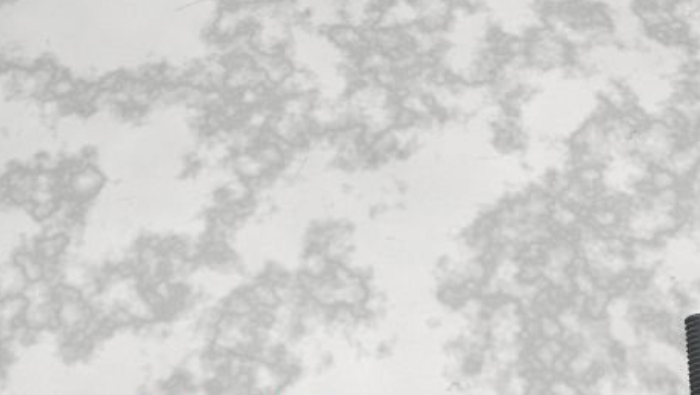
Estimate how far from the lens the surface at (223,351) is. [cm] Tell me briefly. I'd estimate 21.7 centimetres.
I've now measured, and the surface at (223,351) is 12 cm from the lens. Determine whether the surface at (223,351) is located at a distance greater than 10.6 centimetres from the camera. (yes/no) Yes.
